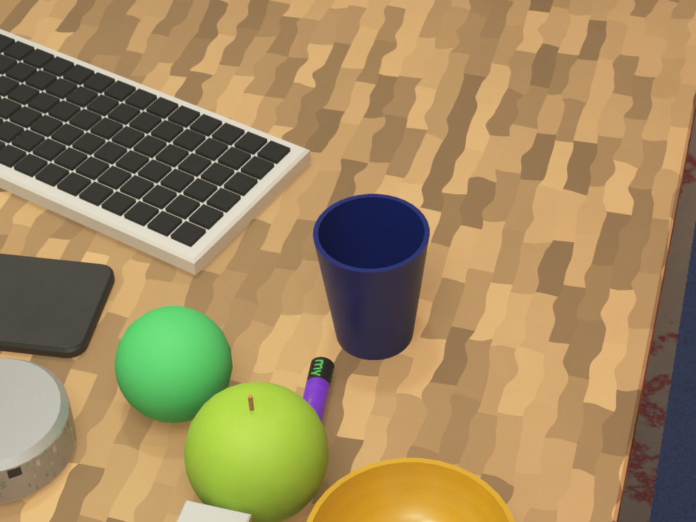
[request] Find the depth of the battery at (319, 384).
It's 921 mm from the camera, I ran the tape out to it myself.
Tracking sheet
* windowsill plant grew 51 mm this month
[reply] Along the camera's viewing axis, the battery at (319, 384) is 921 mm out.
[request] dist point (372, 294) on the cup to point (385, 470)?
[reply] Going straight from point (372, 294) on the cup to point (385, 470) covers 105 mm.
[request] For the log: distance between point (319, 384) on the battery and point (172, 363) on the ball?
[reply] Going straight from point (319, 384) on the battery to point (172, 363) on the ball covers 92 mm.
